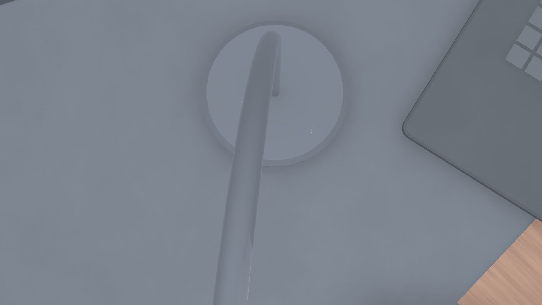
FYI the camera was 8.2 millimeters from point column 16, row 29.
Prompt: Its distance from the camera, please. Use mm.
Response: I think there's been a mix-up: it looks like 625 millimeters, not 8.2 millimeters.

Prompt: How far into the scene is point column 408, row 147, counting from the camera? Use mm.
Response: approximately 617 millimeters

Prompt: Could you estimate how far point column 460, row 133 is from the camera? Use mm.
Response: approximately 605 millimeters

